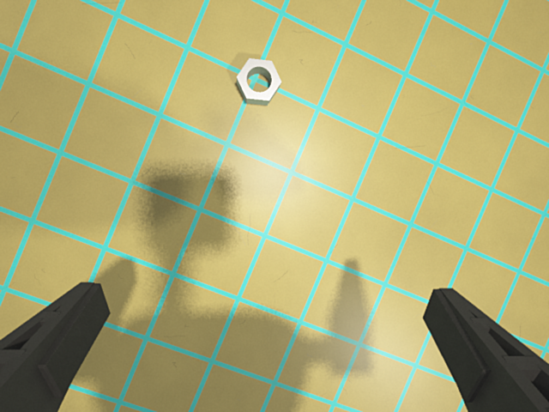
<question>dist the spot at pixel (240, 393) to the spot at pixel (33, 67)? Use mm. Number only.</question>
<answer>199</answer>
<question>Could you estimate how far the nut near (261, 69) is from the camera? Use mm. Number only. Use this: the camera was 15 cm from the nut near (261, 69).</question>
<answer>150</answer>
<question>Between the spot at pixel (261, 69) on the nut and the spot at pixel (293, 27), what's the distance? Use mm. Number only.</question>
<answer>29</answer>
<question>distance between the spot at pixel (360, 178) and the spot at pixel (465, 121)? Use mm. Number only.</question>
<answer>65</answer>
